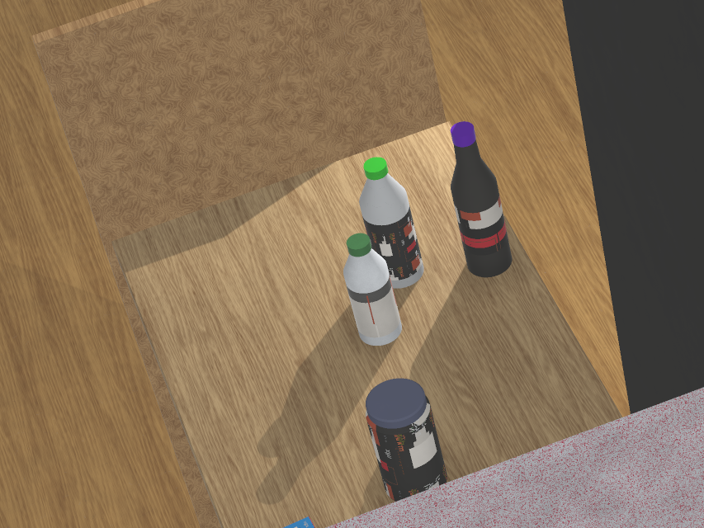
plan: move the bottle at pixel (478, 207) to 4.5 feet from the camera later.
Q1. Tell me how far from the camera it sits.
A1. Maybe 10.7 feet.

